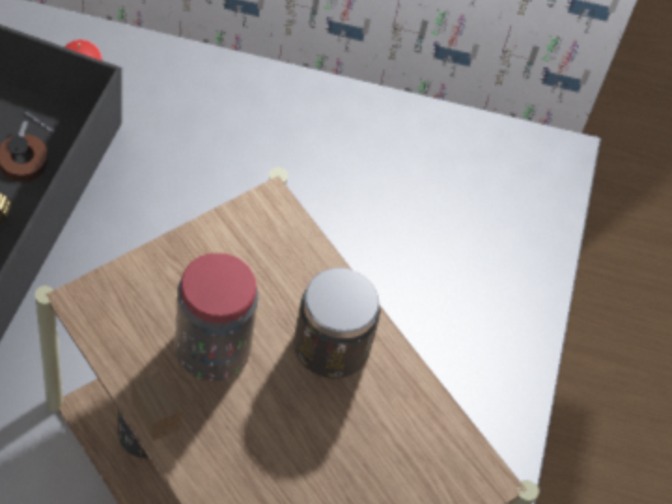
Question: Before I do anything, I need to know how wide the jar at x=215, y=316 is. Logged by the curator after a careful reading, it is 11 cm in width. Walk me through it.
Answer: True size ~ 11.0 cm (given)
So the width is 11.0 cm.
